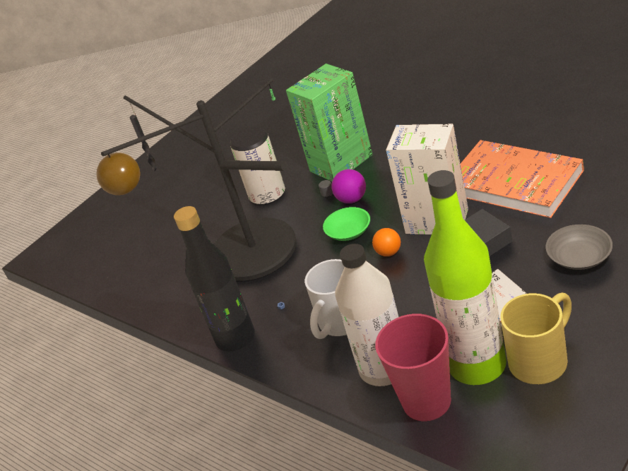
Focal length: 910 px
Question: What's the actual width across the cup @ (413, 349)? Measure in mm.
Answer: 77

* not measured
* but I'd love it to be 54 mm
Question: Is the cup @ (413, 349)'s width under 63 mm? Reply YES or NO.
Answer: NO

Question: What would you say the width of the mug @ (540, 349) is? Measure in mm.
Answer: 72

